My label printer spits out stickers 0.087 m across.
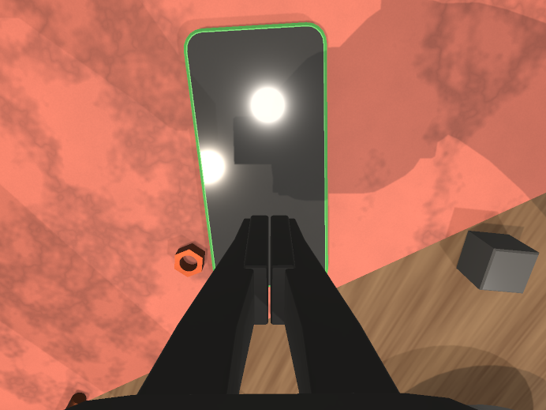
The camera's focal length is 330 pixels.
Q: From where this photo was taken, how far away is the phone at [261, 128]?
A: 0.168 m.
